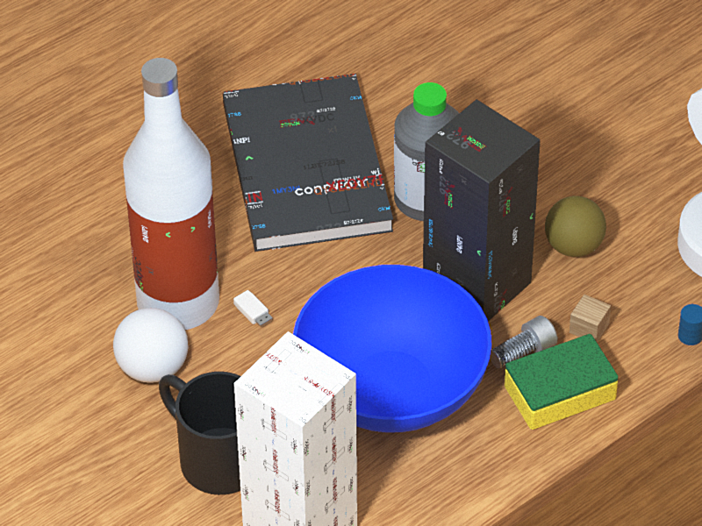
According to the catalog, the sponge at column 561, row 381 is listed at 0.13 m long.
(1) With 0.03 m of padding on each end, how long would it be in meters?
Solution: 0.19
